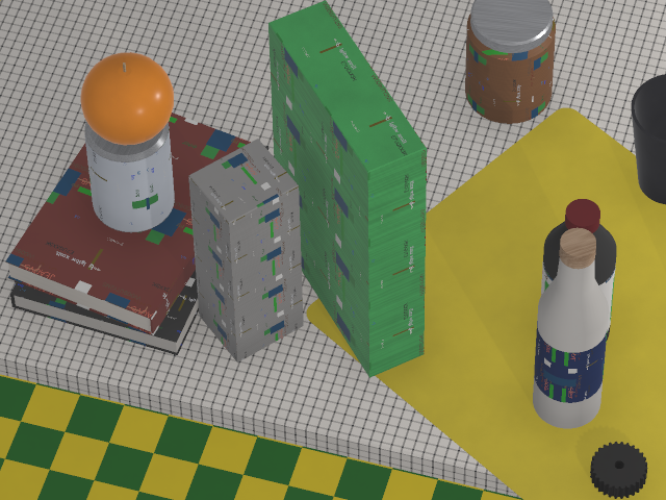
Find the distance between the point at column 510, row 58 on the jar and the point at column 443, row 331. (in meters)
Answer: 0.26
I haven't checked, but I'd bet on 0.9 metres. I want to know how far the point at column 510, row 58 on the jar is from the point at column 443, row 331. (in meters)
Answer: 0.26
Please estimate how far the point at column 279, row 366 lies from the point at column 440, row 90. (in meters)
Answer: 0.35
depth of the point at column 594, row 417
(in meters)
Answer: 3.01
